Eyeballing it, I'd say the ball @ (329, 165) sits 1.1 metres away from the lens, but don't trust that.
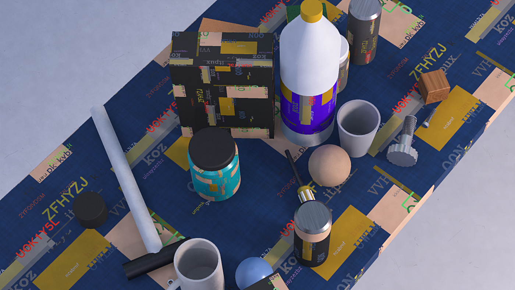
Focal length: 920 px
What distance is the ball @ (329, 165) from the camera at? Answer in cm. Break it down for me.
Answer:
Real span ≈ 6.5 cm
Endpoints: (308, 165), (350, 165)
Span in pixels = 350 − 308 = 42 px
Distance = focal length × real span / span in pixels = 920 × 6.5 / 42 = 142.4 cm
